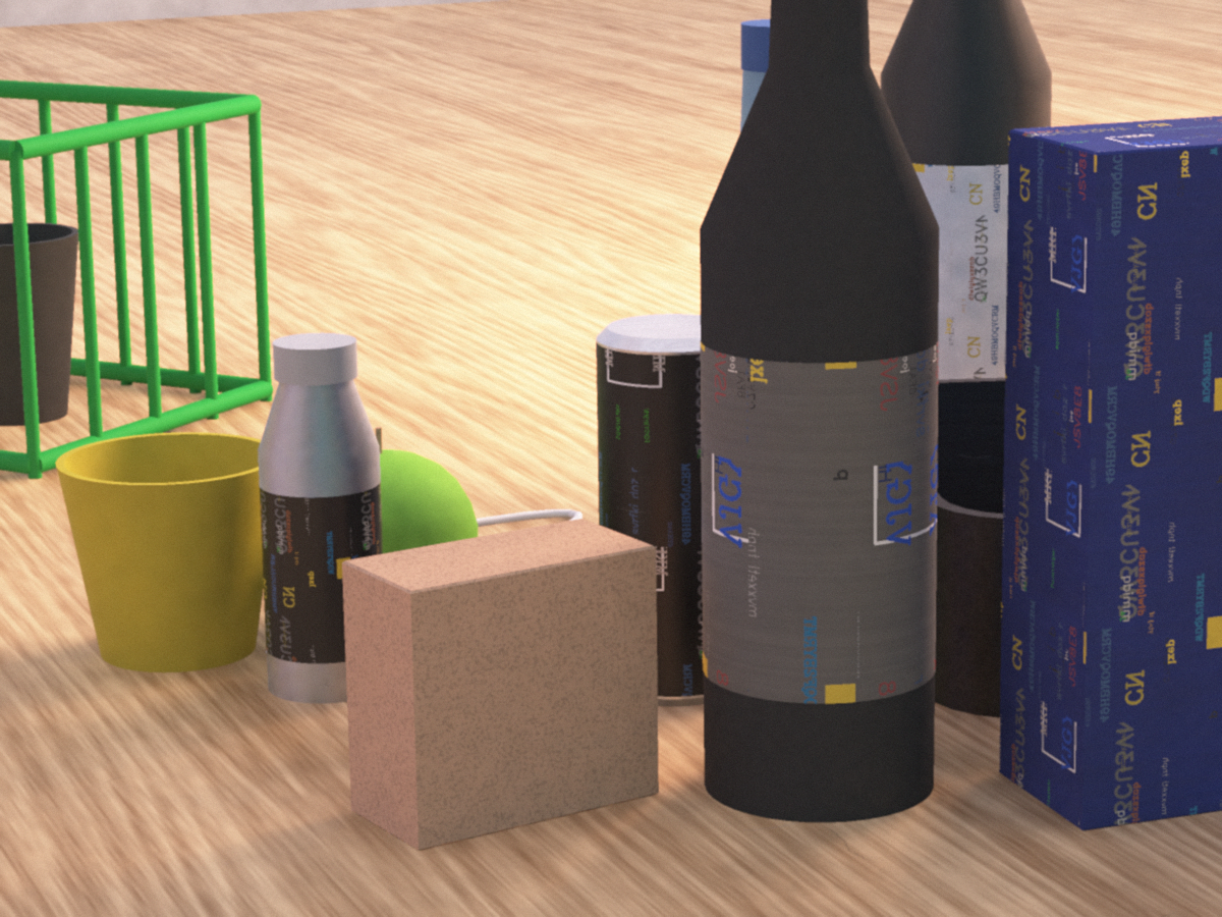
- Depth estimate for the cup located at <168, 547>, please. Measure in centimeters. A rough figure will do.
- Around 114 cm.
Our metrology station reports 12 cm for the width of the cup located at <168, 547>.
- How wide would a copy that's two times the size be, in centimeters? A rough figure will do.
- It works out to 24 cm.
